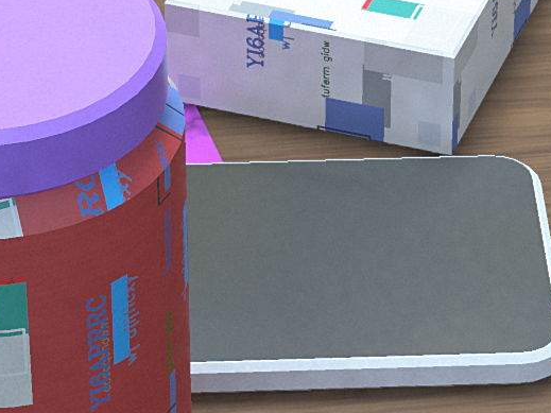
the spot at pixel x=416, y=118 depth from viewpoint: 84.2cm
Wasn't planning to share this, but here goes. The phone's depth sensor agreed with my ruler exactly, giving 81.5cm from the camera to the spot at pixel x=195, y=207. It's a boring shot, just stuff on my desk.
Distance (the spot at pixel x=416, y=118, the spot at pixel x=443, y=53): 2cm
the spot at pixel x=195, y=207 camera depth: 81.5cm
